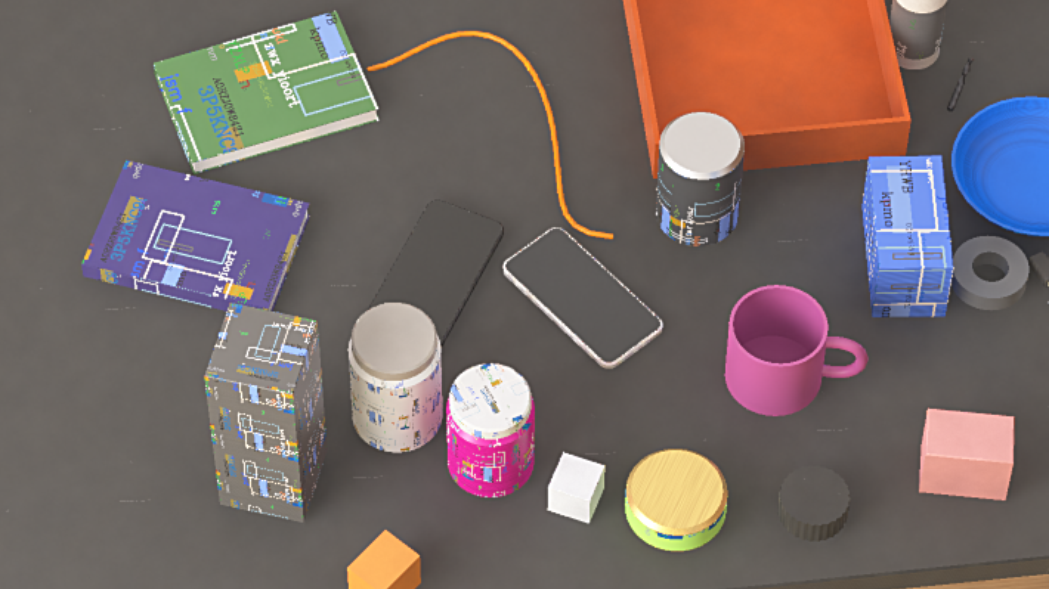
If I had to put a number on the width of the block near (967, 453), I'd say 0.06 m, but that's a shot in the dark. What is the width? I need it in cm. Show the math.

Depth: about 307.2 cm
Endpoints: (921, 450), (1012, 458)
Size in the image = sqrt((1012 - 921)^2 + (458 - 450)^2) = 91 px
Focal length: about 3680 px
Physical size = depth * size in the image / focal length = 307.2 * 91 / 3680 = 7.6 cm
